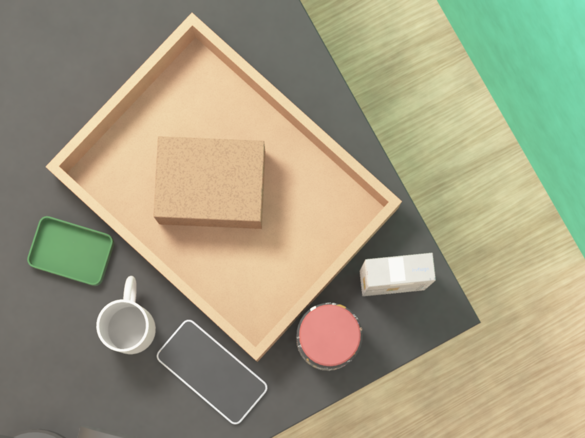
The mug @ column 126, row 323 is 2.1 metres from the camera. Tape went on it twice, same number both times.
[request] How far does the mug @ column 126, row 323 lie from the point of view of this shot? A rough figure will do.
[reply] 2.1 metres
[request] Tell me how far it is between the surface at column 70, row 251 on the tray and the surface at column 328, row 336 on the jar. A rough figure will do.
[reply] Approximately 0.4 metres
